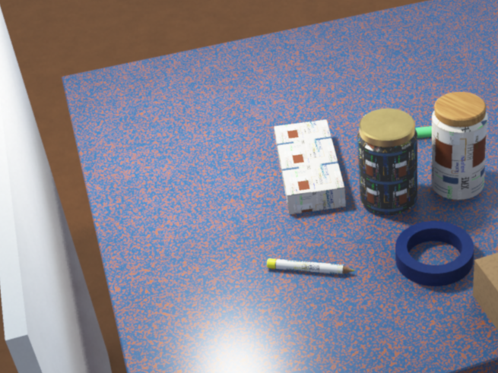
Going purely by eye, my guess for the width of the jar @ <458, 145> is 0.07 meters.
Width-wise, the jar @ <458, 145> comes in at 0.08 meters.
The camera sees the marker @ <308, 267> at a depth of 1.28 meters.
